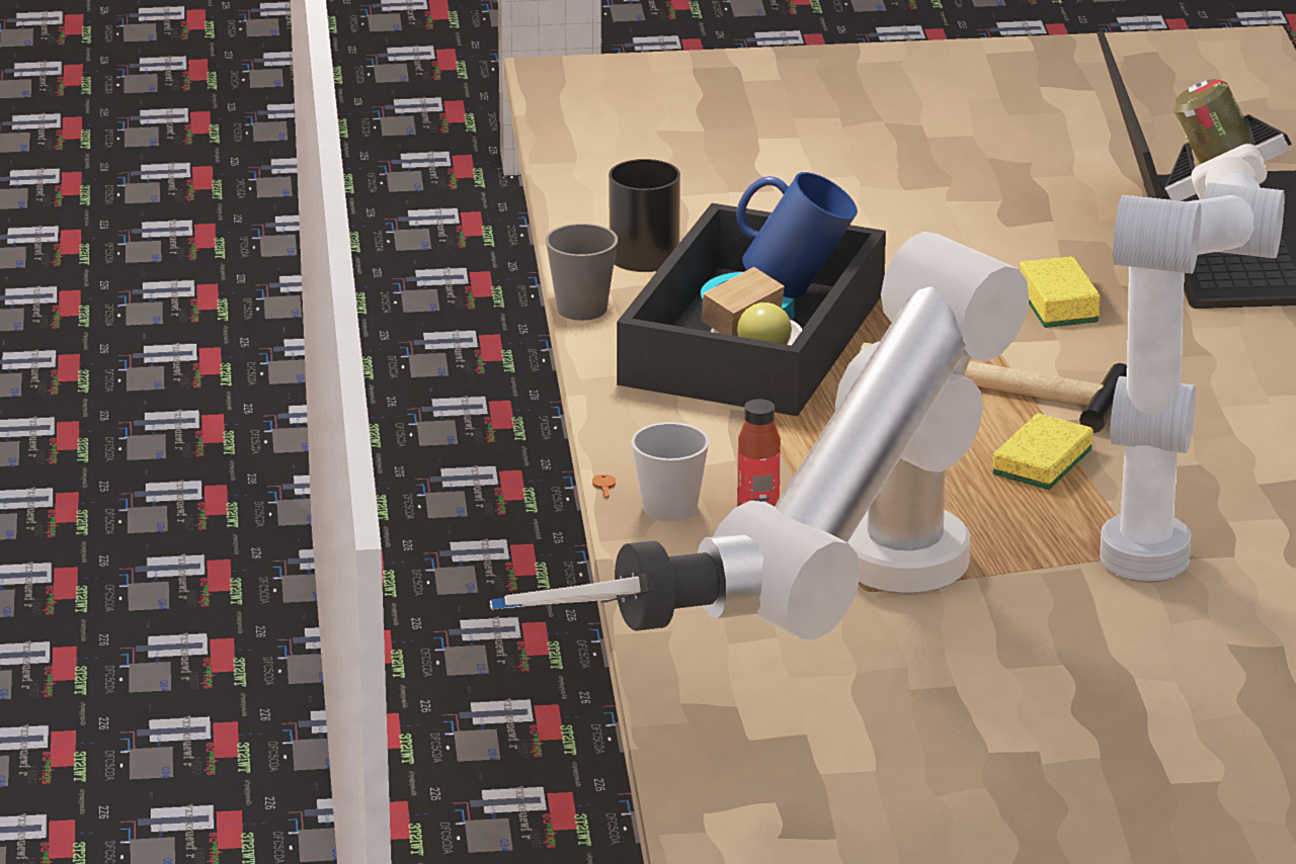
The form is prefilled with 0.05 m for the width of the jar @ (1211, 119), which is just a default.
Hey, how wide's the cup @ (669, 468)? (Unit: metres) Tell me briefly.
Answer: About 0.07 m.
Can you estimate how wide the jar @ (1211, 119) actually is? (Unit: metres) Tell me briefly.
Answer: 0.06 m
